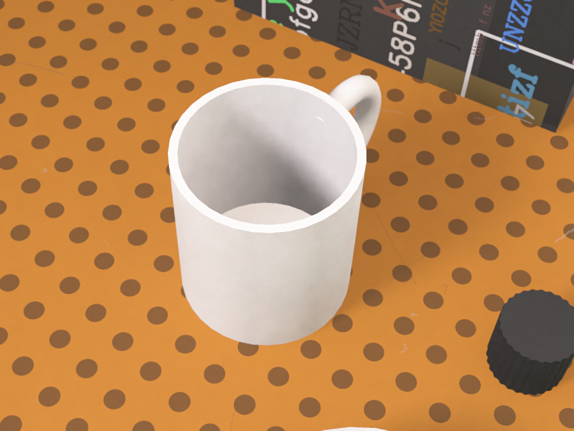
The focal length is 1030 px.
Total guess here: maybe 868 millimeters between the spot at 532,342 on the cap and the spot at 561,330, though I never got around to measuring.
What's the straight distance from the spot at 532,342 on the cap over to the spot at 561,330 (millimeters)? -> 12
